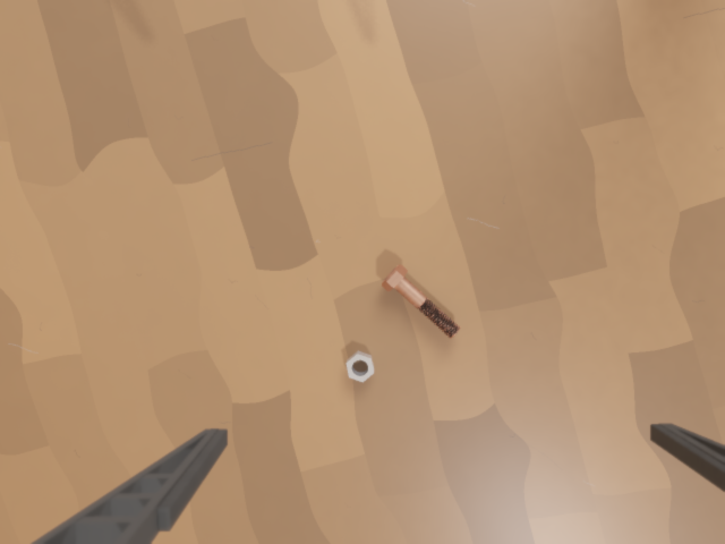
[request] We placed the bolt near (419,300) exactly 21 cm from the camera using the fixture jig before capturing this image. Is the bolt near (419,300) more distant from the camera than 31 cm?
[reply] Nope
